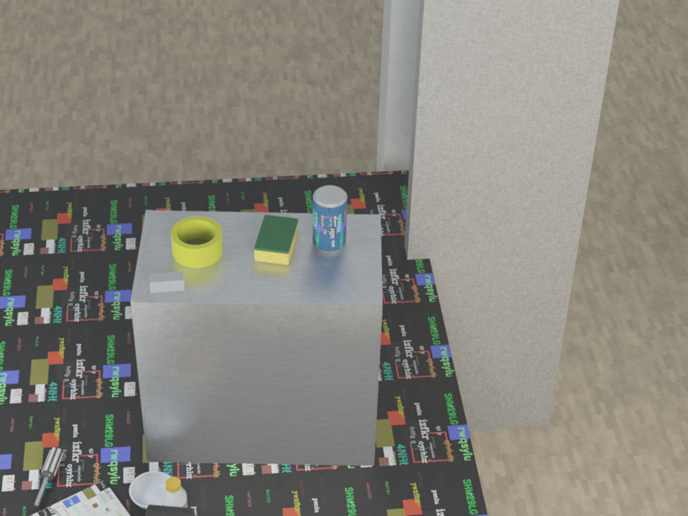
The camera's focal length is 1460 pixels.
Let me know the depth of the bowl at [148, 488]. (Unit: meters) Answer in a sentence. The distance from the camera to the bowl at [148, 488] is 2.99 m.
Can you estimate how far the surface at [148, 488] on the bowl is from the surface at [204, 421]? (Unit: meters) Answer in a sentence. Measured in 3D, the distance from the surface at [148, 488] on the bowl to the surface at [204, 421] is 0.18 m.
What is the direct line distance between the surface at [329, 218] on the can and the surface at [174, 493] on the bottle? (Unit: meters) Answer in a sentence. The 3D distance between the surface at [329, 218] on the can and the surface at [174, 493] on the bottle comes to 0.62 m.
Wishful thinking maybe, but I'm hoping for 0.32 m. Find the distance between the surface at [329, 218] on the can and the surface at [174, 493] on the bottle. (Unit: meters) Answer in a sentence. As the crow flies, the surface at [329, 218] on the can to the surface at [174, 493] on the bottle is 0.62 m.
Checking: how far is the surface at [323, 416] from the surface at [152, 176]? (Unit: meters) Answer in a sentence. Taking depth into account, the surface at [323, 416] and the surface at [152, 176] are 2.04 m apart.
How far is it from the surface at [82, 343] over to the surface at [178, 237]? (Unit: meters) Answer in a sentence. In the real scene, the surface at [82, 343] and the surface at [178, 237] are separated by 0.58 m, point to point.
